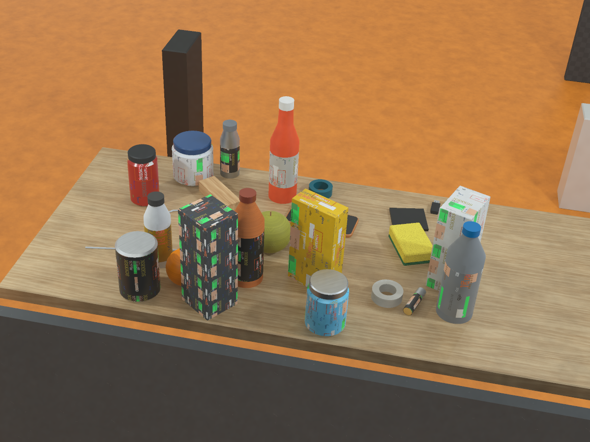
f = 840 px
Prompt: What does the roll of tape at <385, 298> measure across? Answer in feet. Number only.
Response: 0.2

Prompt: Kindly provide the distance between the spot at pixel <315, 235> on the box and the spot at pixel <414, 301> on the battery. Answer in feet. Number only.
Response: 0.7

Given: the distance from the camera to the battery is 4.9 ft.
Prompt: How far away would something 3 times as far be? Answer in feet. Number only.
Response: 14.7

